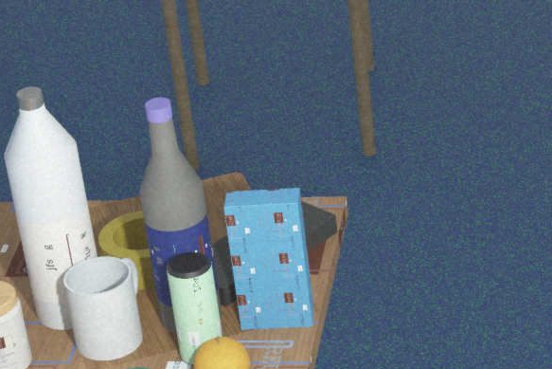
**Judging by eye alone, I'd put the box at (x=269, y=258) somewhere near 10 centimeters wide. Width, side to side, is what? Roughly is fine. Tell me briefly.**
roughly 9 centimeters

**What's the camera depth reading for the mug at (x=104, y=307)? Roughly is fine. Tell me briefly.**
About 249 centimeters.

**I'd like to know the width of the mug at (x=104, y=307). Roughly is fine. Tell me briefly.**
Looks like 8 centimeters.

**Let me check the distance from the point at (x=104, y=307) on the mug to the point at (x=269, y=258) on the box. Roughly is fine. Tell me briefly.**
Around 20 centimeters.

